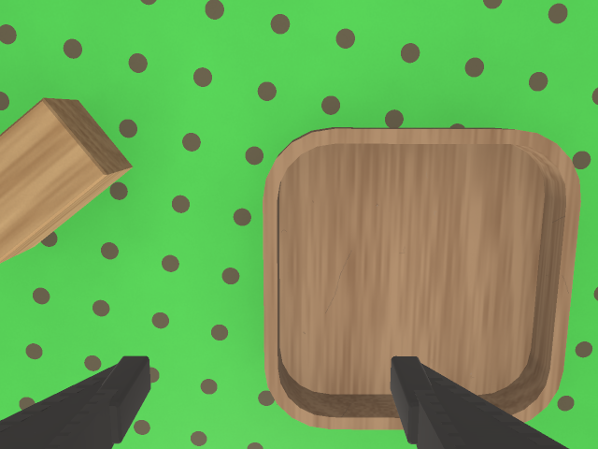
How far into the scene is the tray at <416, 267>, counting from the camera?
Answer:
It's about 23.6 centimeters away.
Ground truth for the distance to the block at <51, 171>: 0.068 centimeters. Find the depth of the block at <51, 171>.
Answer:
It looks closer to 20 centimeters, so I'd double-check that 0.068 centimeters.
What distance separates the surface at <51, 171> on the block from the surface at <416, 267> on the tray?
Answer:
I'd say 14.8 centimeters.
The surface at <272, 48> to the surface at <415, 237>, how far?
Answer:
That's roughly 9.7 centimeters.
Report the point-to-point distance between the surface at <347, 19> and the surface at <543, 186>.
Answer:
Somewhere around 10.5 centimeters.
